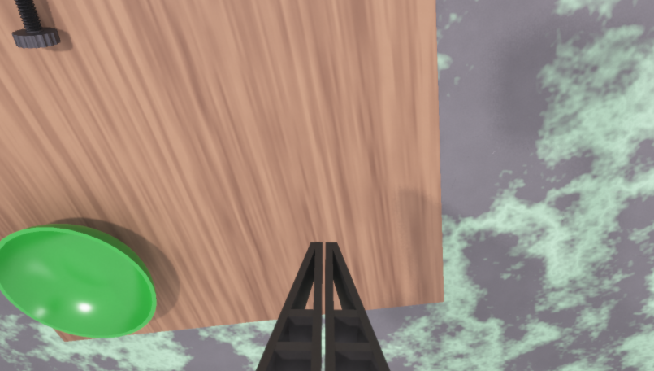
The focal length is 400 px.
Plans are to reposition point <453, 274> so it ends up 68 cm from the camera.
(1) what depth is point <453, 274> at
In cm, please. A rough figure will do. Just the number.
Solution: 30
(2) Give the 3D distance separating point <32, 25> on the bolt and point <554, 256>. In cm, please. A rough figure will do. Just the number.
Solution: 34
